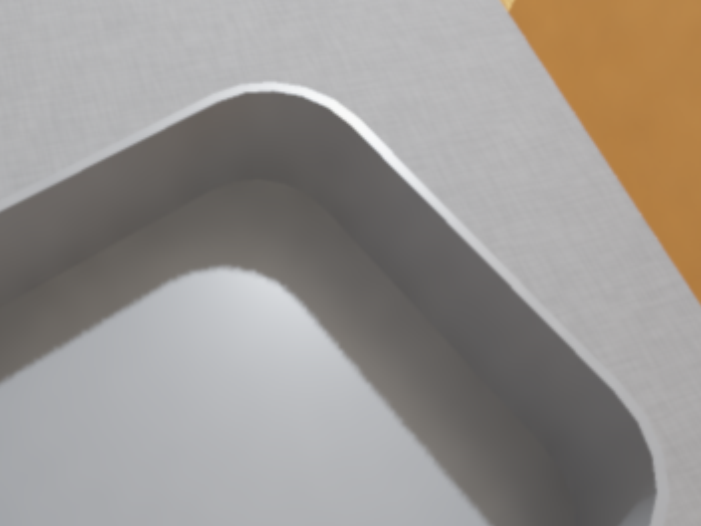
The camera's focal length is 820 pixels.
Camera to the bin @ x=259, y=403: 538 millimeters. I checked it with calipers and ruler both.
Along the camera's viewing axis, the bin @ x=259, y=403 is 538 millimeters out.
